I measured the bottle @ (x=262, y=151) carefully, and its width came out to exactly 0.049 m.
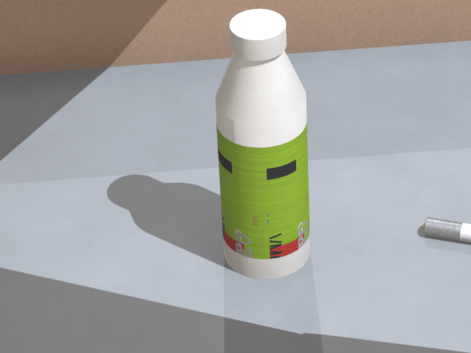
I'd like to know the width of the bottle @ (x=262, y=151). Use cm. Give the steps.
Actual span = 4.9 cm, as given
So the width is 4.9 cm.
